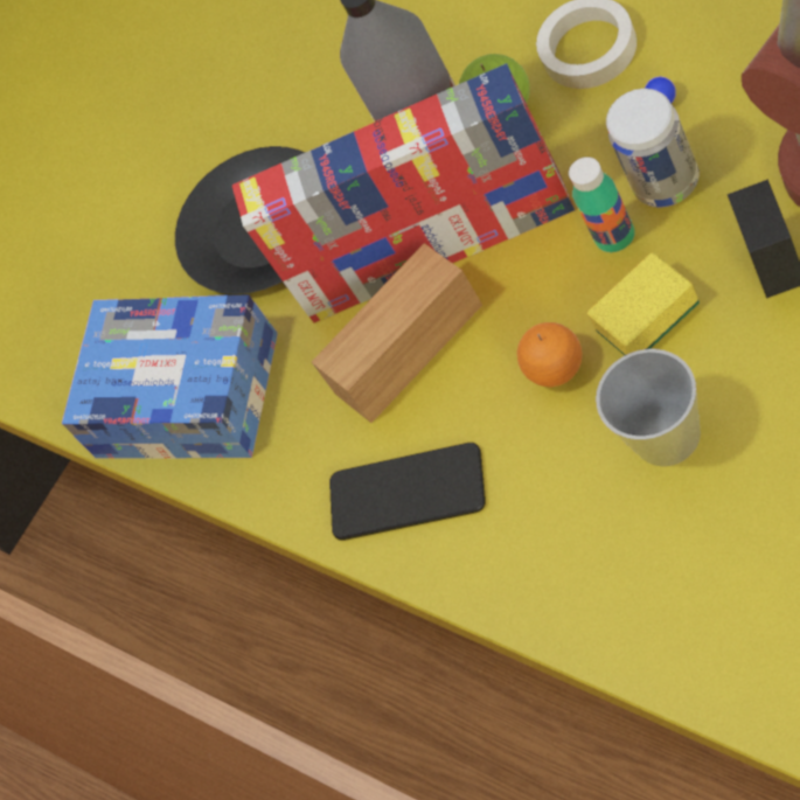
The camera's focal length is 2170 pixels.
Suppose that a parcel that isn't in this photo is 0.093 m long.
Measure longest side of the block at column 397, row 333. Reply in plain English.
Looks like 0.17 m.
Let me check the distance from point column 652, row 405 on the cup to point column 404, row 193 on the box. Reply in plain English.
Approximately 0.31 m.
